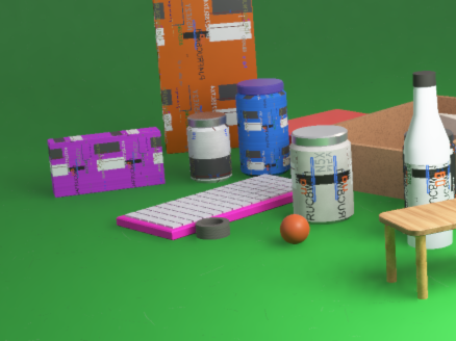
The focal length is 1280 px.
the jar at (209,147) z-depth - 6.8 ft.
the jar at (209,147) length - 0.4 ft.
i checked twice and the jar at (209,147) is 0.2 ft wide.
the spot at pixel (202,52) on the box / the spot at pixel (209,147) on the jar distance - 0.8 ft.
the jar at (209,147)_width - 0.2 ft.
